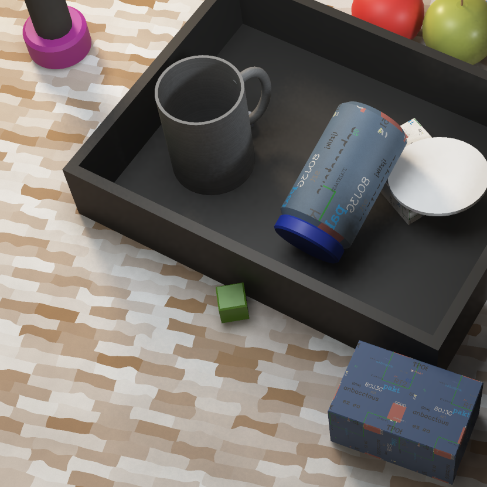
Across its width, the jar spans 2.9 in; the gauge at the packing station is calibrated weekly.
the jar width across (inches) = 2.9
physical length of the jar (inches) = 5.9
